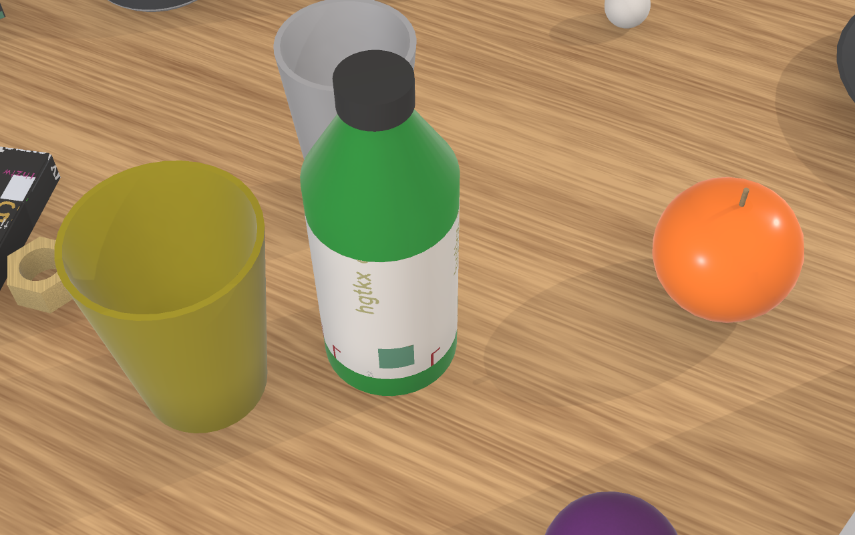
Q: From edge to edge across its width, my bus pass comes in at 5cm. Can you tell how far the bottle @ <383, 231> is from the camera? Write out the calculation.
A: Actual span ~ 6.2 cm
Endpoints: (306, 223), (458, 223)
Apparent span = 458 - 306 = 152 px
Focal length ~ 1080 px
Depth = focal length * actual span / apparent span = 1080 * 6.2 / 152 = 44.1 cm
